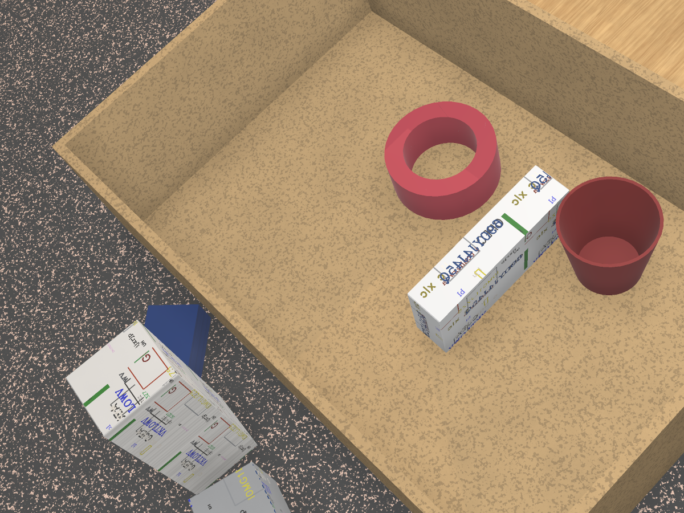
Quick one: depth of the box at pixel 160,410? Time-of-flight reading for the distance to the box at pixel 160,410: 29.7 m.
I think there's been a mix-up: it looks like 29.7 inches, not 29.7 m.
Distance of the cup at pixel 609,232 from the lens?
35.6 inches
